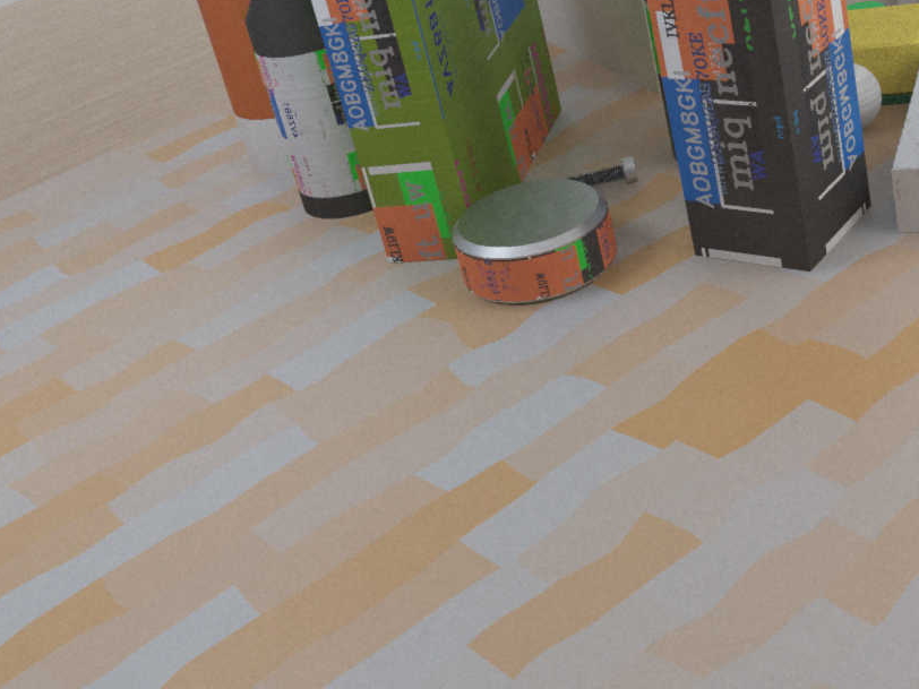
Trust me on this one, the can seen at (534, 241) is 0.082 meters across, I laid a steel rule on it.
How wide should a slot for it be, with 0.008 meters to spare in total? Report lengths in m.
It works out to 0.09 meters.

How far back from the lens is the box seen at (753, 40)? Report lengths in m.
It's 0.705 meters away.

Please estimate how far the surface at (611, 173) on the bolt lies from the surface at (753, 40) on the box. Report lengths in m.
I get 0.197 meters.

